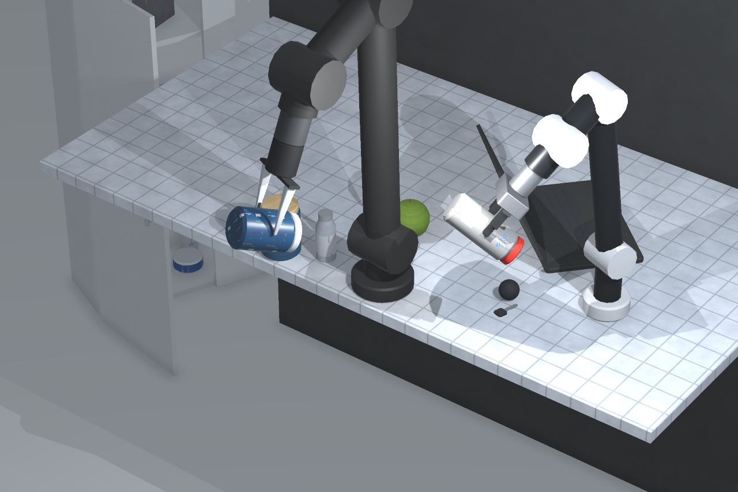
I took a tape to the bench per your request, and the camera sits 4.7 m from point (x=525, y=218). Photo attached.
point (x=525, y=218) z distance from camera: 4.7 m
